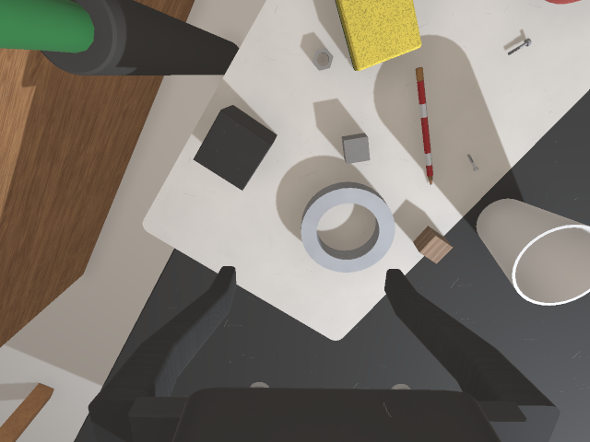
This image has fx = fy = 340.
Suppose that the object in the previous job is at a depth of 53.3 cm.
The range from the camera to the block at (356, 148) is 36.9 cm.
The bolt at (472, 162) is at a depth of 39.3 cm.
